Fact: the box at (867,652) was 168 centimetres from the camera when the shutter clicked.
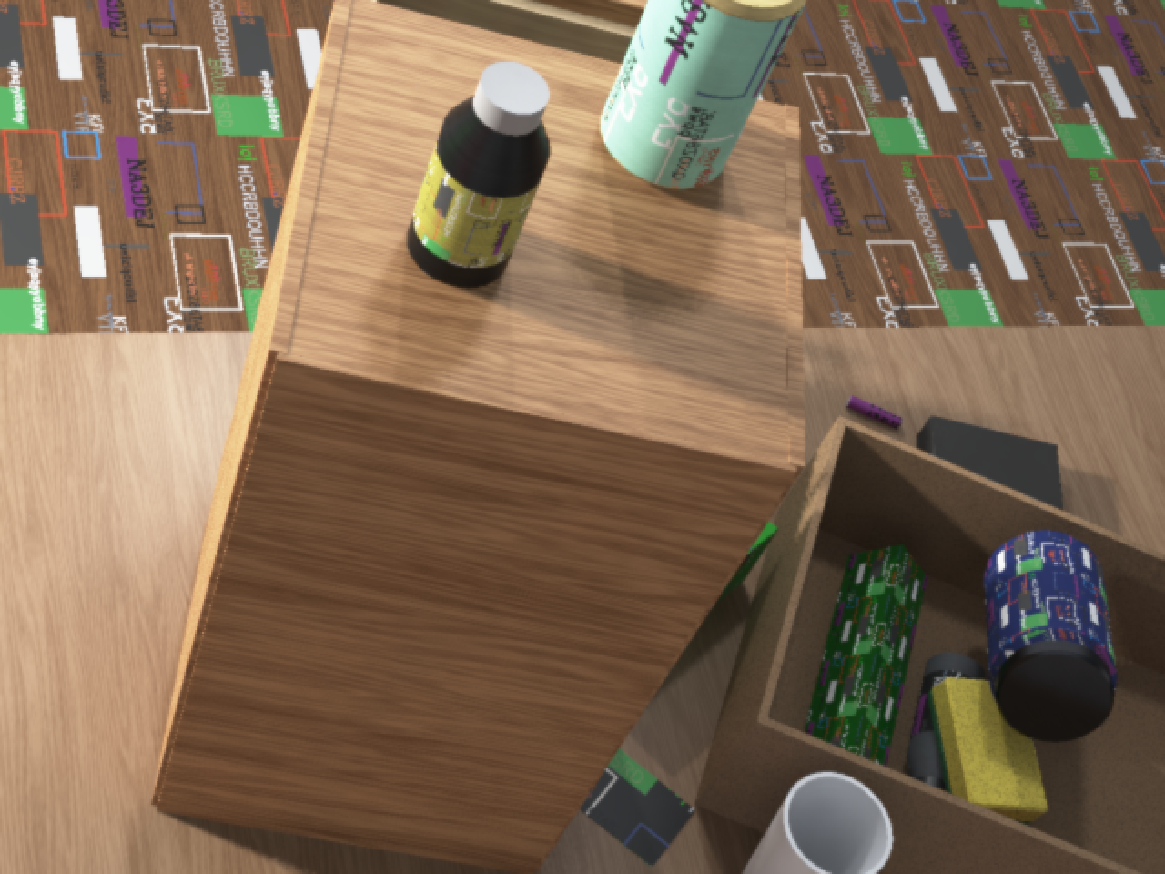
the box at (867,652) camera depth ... 168 centimetres
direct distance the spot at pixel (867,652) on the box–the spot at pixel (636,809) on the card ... 24 centimetres
